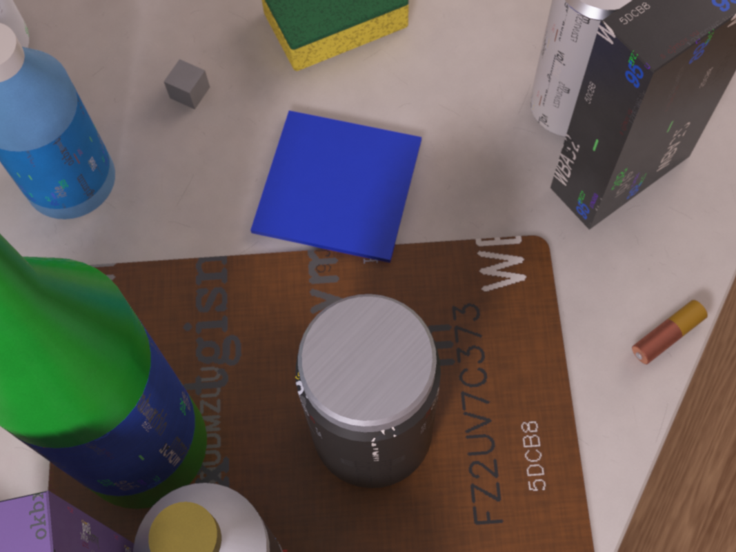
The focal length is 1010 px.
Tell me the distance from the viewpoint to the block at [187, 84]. Approximately 26.7 in.
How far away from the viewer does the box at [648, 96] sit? Approximately 20.2 in.
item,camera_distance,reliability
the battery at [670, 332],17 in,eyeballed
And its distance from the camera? Approximately 23.9 in.
